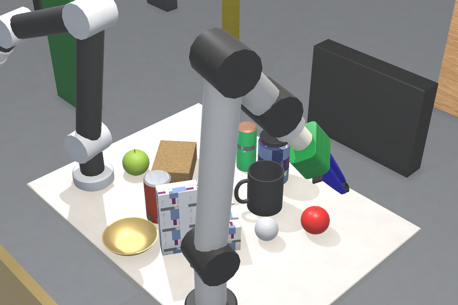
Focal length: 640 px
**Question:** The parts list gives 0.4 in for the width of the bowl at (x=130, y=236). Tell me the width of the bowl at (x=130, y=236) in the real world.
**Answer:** 0.4 in can't be right. It looks like about 0.4 feet.

